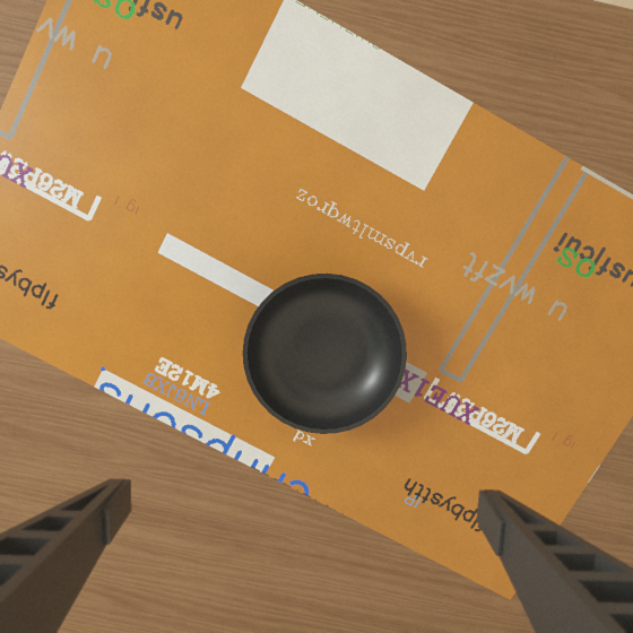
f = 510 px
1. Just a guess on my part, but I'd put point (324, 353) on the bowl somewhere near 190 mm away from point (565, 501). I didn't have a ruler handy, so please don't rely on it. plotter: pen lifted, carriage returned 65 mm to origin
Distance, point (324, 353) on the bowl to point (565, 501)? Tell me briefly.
Close to 200 mm.
